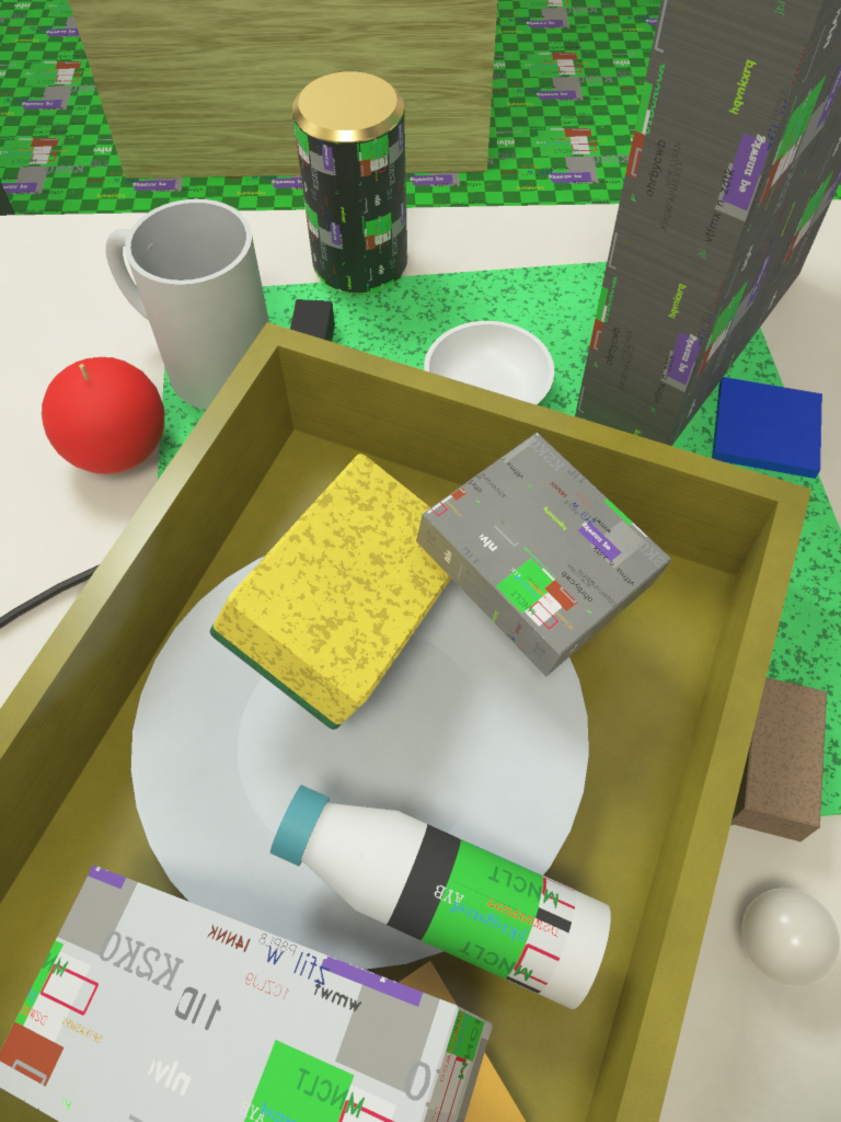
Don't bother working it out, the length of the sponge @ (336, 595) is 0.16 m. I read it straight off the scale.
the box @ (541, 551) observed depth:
0.58 m
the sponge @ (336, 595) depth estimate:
0.57 m
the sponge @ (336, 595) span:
0.16 m
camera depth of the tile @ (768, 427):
0.77 m
